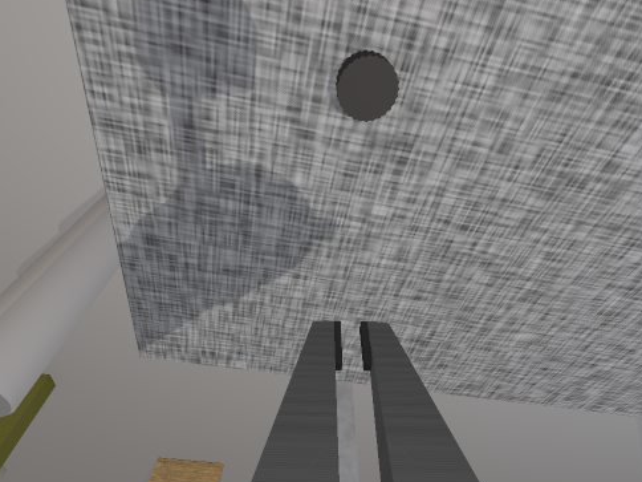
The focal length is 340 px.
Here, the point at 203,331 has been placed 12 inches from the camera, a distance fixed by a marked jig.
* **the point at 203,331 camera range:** 12 inches
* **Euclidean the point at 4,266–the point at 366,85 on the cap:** 54 inches
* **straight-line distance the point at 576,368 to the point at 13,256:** 55 inches
